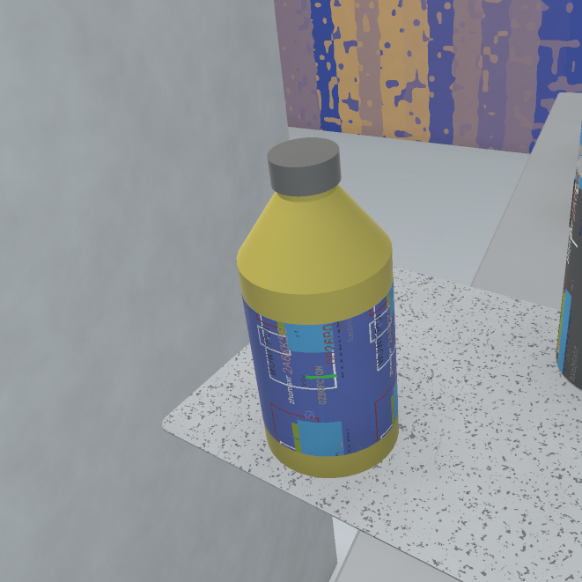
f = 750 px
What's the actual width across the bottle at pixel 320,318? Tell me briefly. Around 7 cm, I'd say.
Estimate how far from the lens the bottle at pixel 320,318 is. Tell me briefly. Approximately 31 cm.
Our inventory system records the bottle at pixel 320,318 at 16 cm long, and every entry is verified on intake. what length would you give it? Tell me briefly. 16 cm end to end.
